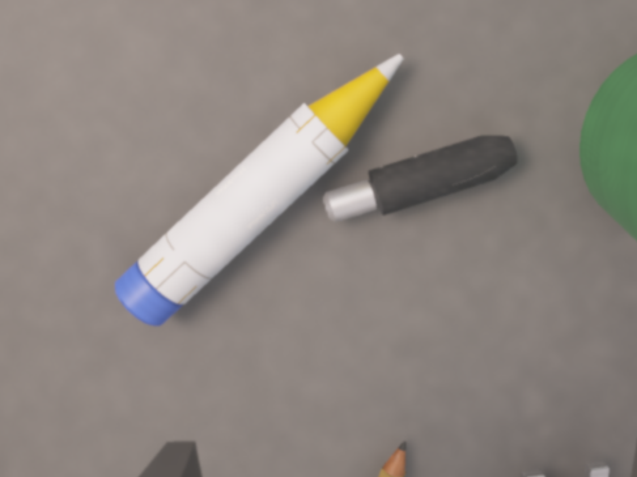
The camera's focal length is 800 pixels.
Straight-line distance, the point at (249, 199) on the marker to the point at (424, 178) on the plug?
The distance is about 4.6 cm.
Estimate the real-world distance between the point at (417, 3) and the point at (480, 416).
12.9 cm or so.
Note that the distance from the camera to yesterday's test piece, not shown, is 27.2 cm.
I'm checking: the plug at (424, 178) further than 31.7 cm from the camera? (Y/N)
N
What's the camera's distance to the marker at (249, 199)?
Roughly 20.2 cm.
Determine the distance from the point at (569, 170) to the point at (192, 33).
Estimated: 11.2 cm.
